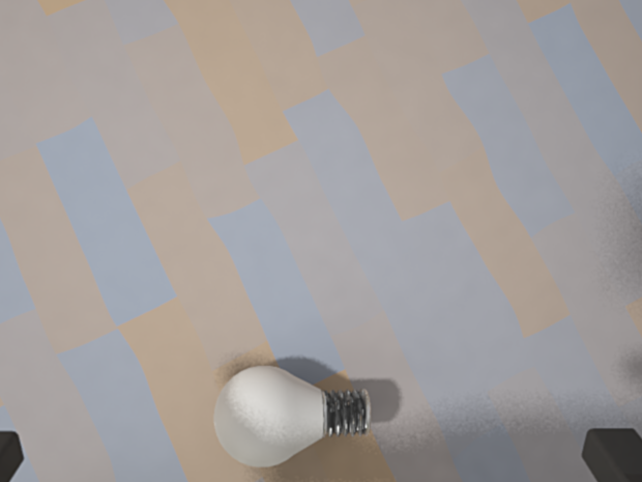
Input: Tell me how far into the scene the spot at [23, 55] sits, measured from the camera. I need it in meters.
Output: 0.182 m
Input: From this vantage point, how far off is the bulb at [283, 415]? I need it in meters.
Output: 0.149 m
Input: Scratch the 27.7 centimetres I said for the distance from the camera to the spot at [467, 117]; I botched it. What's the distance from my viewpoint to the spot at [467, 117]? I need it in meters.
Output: 0.197 m
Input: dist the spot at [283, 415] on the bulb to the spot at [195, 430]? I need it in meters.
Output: 0.039 m
